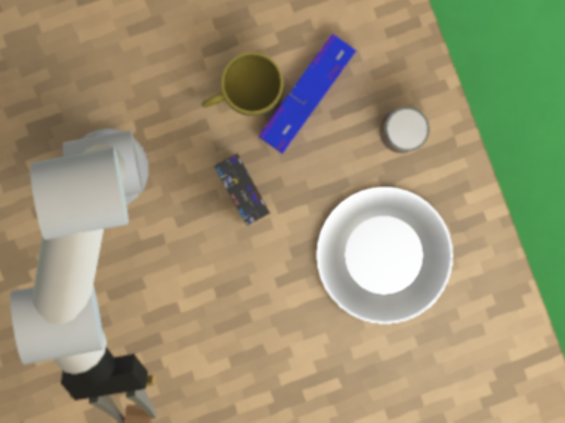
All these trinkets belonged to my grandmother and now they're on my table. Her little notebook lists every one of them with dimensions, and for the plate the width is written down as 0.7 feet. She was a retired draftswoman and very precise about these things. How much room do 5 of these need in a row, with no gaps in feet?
That would be 3.5 feet.
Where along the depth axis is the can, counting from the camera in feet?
It's 10.5 feet away.
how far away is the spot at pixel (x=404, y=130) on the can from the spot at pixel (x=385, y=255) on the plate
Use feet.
It comes to 0.8 feet.
